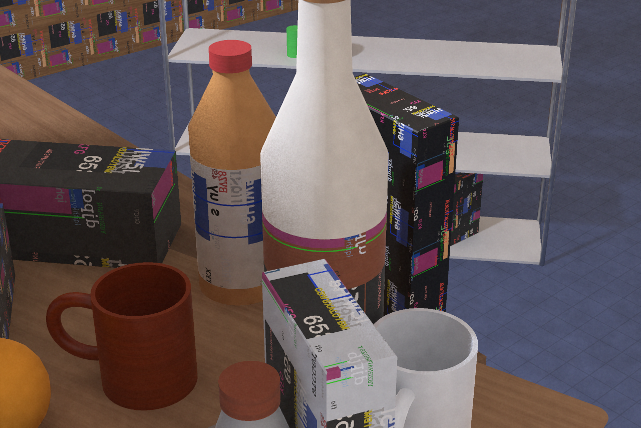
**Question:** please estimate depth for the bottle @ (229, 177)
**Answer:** Depth: 77.8 cm.

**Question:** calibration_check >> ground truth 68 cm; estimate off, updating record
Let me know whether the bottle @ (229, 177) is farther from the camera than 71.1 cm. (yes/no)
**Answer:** no

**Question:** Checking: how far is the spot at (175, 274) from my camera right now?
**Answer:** The camera is 64.8 cm from the spot at (175, 274).

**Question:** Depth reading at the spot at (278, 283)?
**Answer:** 49.3 cm from the camera.

